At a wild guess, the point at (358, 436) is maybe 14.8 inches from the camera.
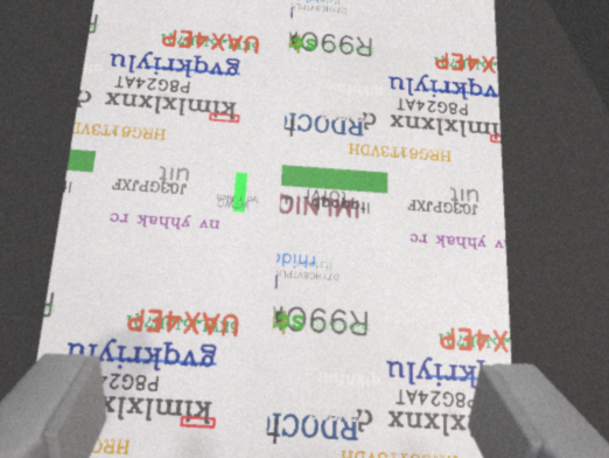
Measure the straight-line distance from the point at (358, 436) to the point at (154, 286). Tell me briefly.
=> Estimated: 4.4 inches.
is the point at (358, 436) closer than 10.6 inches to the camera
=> yes
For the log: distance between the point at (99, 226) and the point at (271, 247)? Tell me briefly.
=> Just about 3.1 inches.
